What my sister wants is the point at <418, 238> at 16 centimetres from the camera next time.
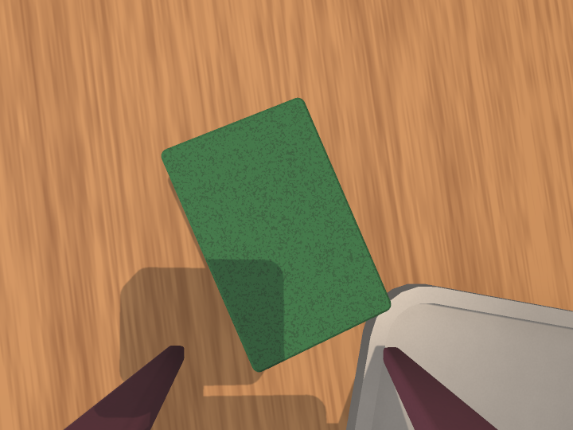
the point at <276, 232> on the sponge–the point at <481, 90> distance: 12.5 centimetres
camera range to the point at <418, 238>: 18.4 centimetres
